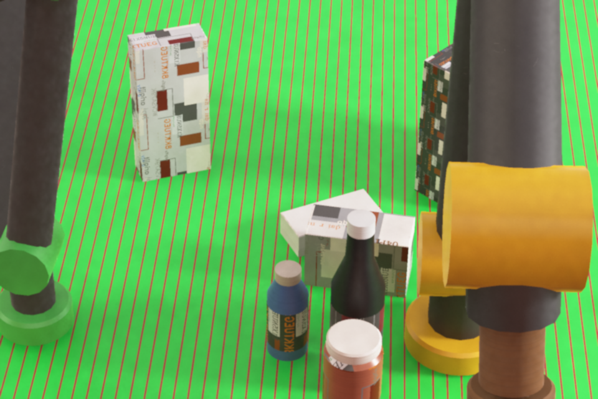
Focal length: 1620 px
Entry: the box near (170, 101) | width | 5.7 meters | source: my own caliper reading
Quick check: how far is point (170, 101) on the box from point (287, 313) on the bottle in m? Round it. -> Around 0.4 meters.
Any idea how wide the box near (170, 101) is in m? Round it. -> I think there's been a mix-up: it looks like 0.1 meters, not 5.7 meters.
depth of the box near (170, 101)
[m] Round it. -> Around 2.1 meters.
